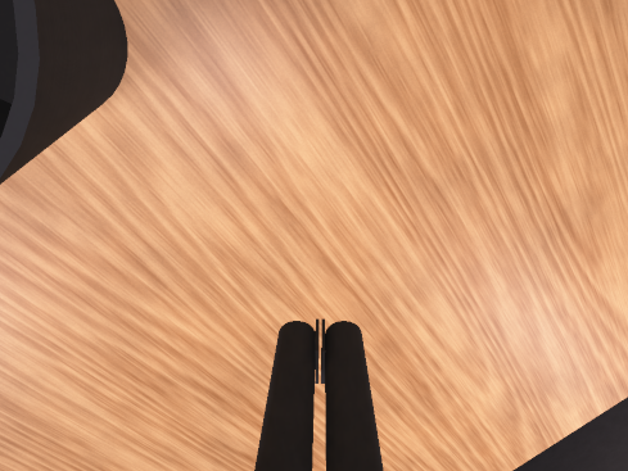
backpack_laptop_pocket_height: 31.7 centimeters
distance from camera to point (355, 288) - 20.6 centimeters
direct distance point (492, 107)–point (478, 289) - 10.7 centimeters
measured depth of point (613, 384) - 28.1 centimeters
